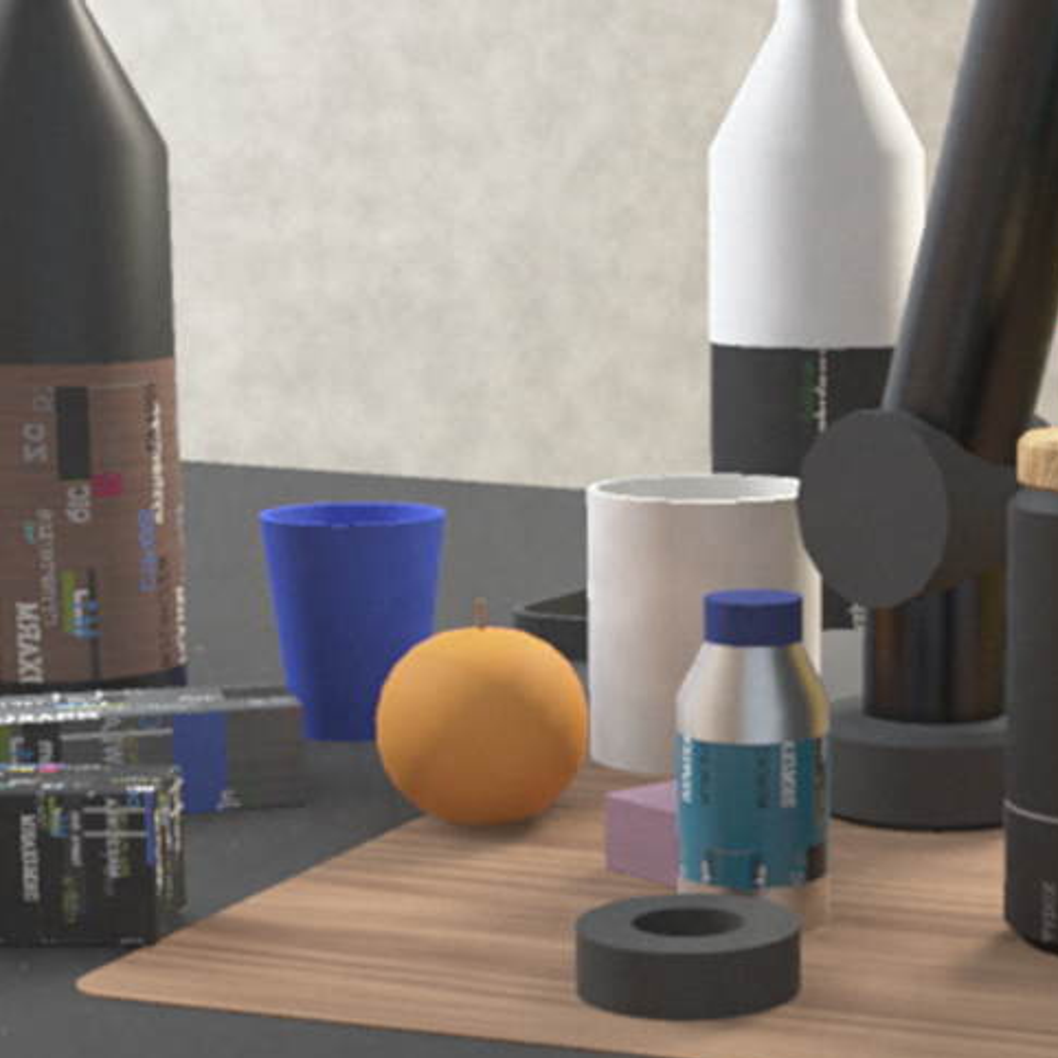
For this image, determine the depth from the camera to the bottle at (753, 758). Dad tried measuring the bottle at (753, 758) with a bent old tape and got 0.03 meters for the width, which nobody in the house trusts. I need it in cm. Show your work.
Actual span ~ 4.5 cm
Edges: (677, 760), (828, 760)
Span in the image = 828 - 677 = 151 px
Focal length ~ 2840 px
Distance from the camera = focal length * actual span / span in the image = 2840 * 4.5 / 151 = 84.6 cm
